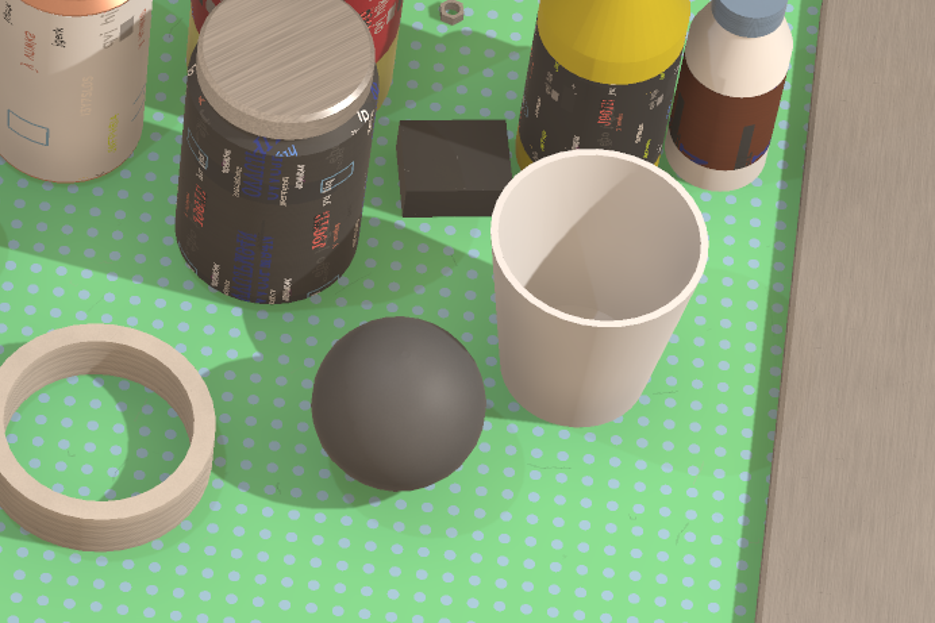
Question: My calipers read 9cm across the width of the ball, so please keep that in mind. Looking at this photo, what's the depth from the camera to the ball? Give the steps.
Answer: Real size ~ 9.0 cm (given)
Opposite edges: (329, 351), (468, 456)
Apparent size = sqrt((468 - 329)**2 + (456 - 351)**2) = 174 px
Focal length ~ 5060 px
Distance from the camera = focal length * real size / apparent size = 5060 * 9.0 / 174 = 261.7 cm
